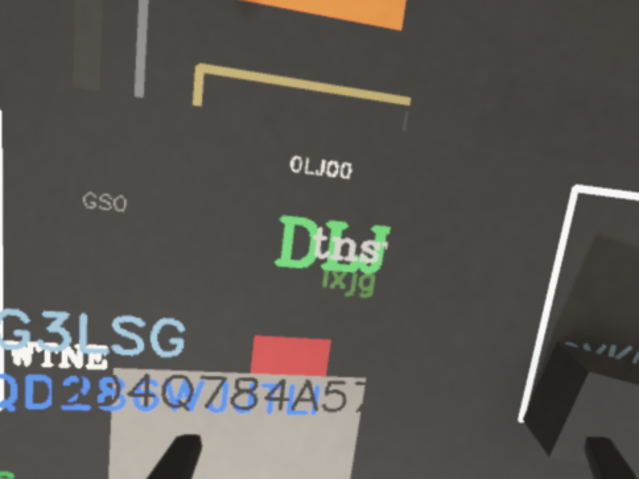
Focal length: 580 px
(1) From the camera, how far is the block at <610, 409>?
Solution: 184 mm.
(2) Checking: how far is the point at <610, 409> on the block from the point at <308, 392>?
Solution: 102 mm.
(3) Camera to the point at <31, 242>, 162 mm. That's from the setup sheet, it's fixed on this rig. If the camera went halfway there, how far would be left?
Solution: 81 mm.
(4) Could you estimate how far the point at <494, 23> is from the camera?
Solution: 155 mm.
